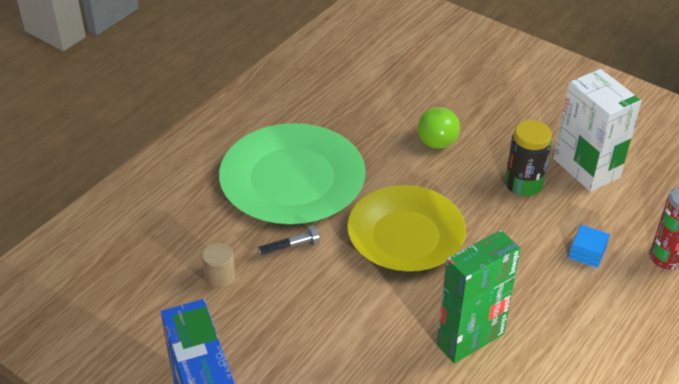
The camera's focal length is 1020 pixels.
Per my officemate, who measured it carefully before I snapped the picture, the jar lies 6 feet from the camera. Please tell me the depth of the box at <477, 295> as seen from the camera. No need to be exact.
5 feet

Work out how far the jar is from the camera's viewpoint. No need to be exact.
6 feet

